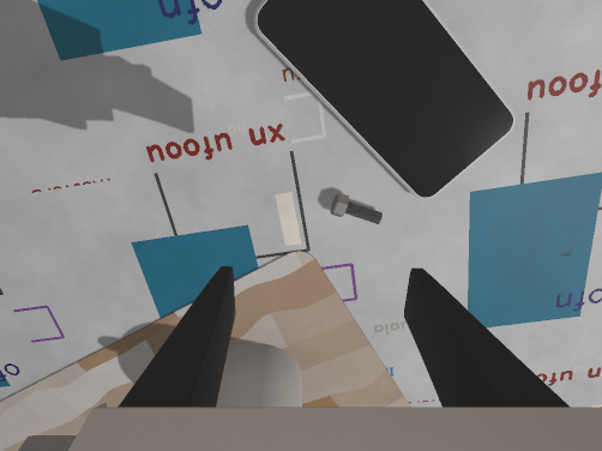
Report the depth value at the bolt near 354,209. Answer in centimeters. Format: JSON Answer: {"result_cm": 22.6}
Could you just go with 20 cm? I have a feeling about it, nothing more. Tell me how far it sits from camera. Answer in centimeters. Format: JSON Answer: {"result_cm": 22.6}
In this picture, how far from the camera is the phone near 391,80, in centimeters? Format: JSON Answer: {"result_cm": 19.7}
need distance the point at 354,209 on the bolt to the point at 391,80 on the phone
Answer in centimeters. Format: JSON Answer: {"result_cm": 7.3}
